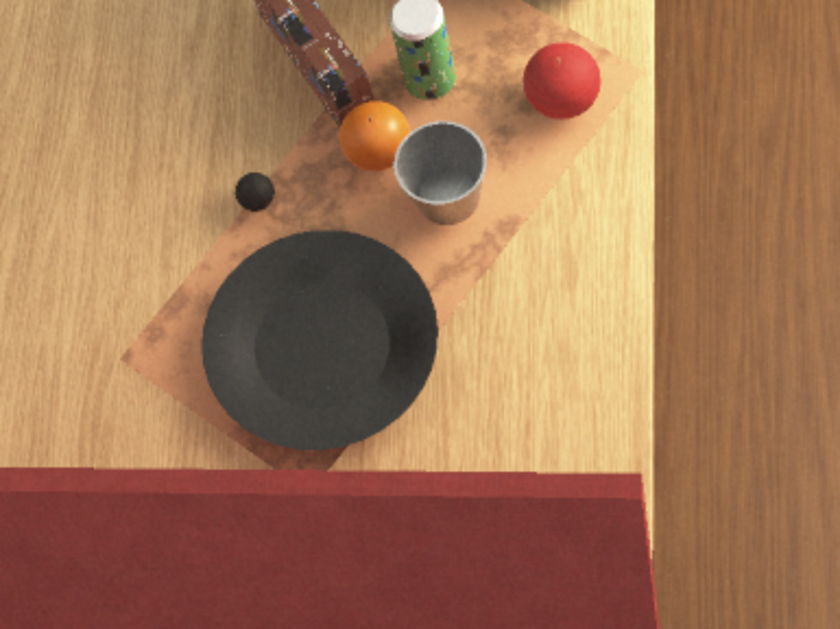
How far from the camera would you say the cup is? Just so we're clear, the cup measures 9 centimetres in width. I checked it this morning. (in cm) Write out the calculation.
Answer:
Real span ≈ 9.0 cm (given)
Opposite edges: (396, 172), (483, 172)
Apparent span = 483 - 396 = 87 px
Focal length ≈ 2650 px
Depth = focal length * real span / apparent span = 2650 * 9.0 / 87 = 274.1 cm
